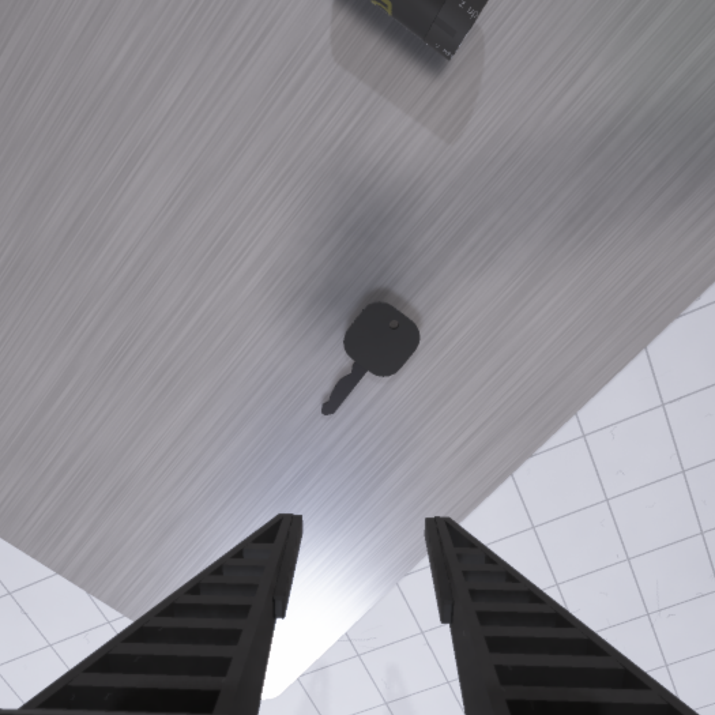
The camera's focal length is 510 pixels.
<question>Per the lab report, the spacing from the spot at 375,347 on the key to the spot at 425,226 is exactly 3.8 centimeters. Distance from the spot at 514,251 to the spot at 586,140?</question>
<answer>I get 3.4 centimeters.</answer>
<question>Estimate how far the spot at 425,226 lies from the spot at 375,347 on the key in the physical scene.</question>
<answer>The answer is 3.8 centimeters.</answer>
